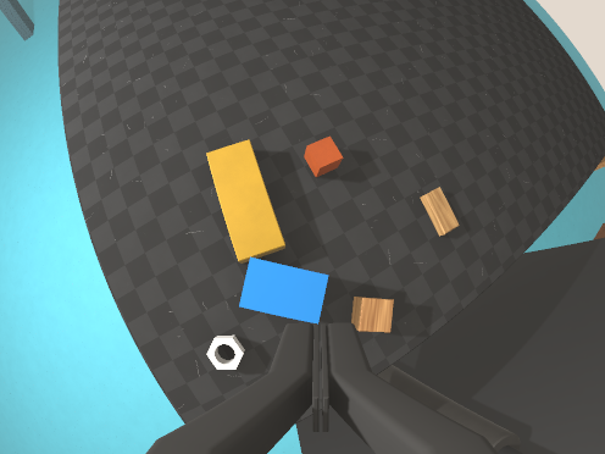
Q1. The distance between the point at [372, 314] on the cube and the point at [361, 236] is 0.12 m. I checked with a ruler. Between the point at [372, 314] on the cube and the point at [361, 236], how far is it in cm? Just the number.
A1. 12

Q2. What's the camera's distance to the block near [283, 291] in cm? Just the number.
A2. 34

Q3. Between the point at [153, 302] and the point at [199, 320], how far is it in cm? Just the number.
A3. 7.5

